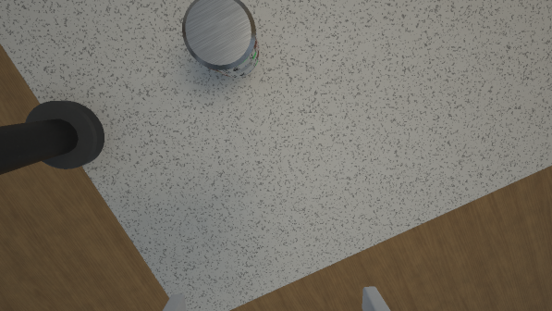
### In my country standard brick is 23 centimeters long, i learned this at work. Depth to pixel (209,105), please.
37.3 centimeters

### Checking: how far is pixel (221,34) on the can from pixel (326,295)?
141.3 centimeters

